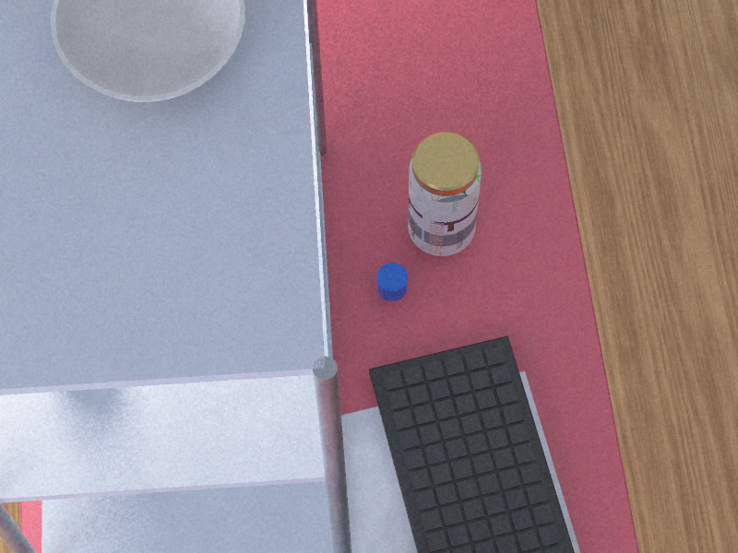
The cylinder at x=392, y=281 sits 62.5 inches from the camera.
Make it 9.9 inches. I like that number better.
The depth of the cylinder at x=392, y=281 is 62.5 inches.
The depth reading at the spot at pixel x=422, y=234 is 62.5 inches.
